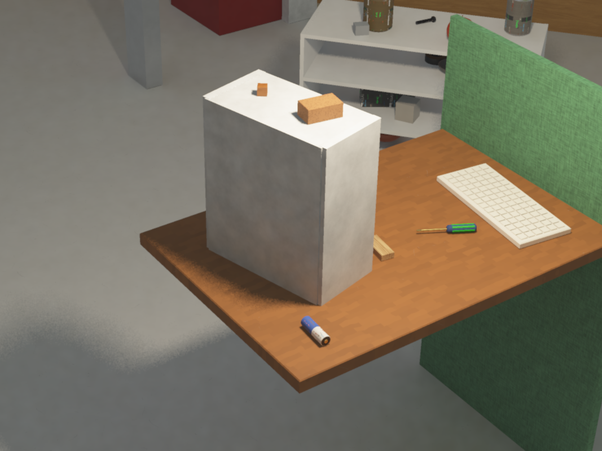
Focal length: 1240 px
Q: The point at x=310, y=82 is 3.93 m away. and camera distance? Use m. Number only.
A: 3.93
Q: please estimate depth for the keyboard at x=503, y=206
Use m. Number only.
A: 2.81
